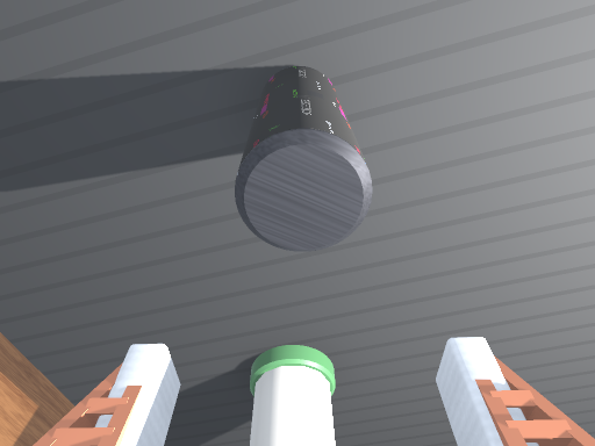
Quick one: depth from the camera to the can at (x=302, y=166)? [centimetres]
13.3 centimeters.
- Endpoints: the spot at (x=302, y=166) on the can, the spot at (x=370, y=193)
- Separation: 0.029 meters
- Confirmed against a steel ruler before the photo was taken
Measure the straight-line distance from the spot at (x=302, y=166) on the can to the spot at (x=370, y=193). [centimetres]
2.9 centimeters.
